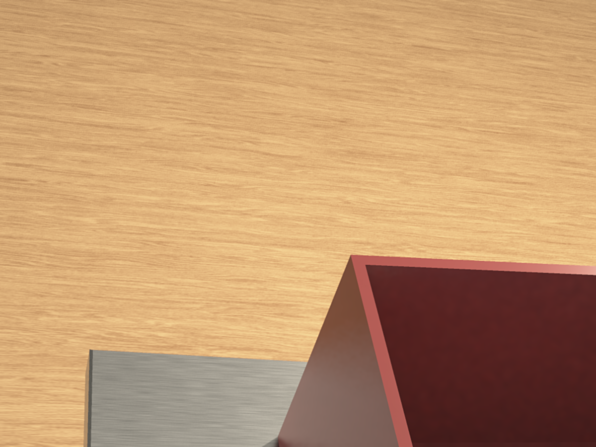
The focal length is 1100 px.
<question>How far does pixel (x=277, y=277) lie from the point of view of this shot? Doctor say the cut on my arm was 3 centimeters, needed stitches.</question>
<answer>about 206 centimeters</answer>
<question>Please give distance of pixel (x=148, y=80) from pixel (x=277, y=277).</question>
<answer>about 59 centimeters</answer>
